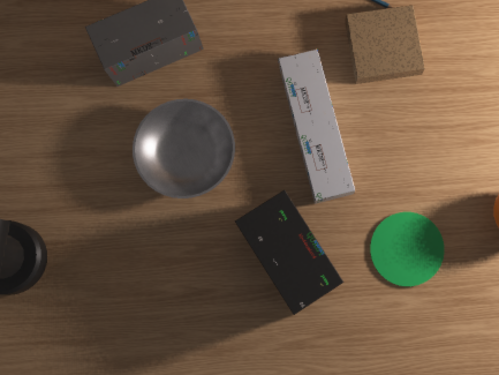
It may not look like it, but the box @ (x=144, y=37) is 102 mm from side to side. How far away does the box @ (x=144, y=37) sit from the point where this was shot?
~869 mm.

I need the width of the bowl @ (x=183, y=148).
~108 mm.

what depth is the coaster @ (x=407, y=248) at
~911 mm.

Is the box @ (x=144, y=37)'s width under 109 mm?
Yes.

